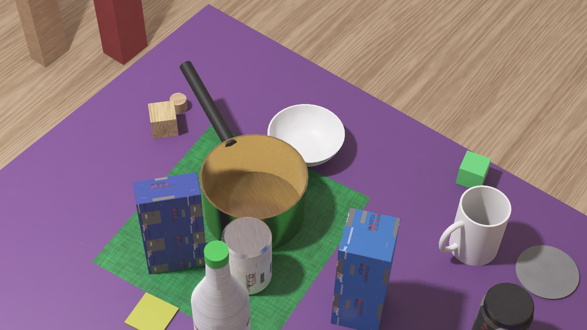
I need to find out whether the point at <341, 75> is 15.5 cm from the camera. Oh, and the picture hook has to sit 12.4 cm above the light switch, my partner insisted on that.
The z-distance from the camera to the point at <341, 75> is 289.8 cm.
